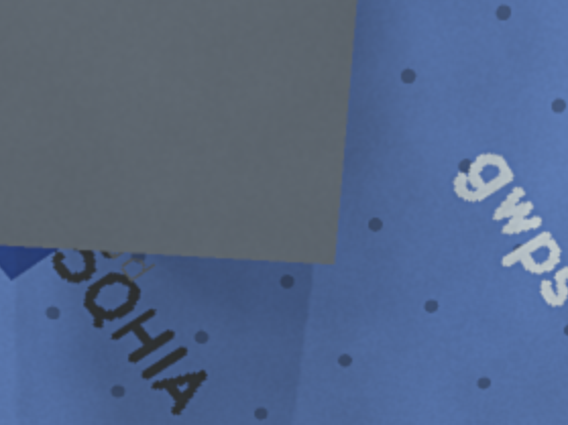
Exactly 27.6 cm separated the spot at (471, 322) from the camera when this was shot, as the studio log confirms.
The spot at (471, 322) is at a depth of 27.6 cm.
